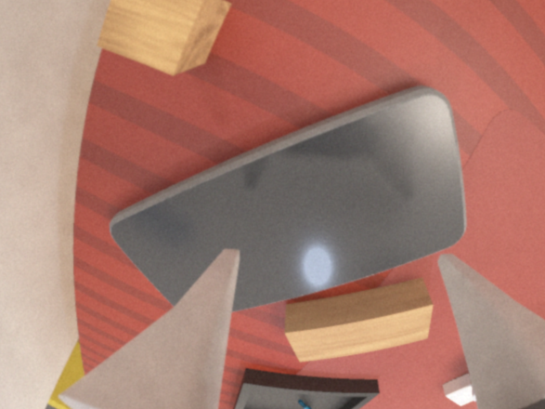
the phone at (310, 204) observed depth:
110 mm.
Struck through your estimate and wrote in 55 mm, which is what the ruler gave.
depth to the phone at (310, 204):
55 mm.
